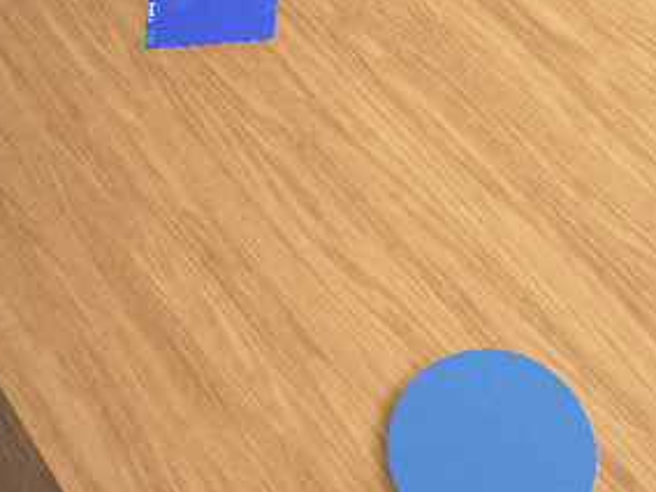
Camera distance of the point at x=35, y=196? 476 mm.
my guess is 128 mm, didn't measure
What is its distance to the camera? 476 mm.
